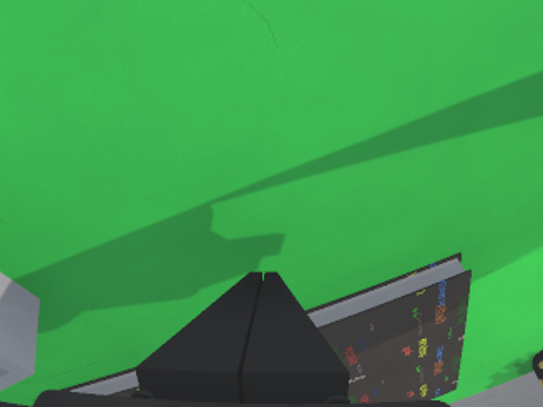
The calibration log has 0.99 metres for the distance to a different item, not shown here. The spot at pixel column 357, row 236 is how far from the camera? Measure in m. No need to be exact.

0.16 metres

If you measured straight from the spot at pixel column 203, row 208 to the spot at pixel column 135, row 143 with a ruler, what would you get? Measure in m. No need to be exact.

0.03 metres

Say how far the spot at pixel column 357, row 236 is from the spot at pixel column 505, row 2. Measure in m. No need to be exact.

0.09 metres

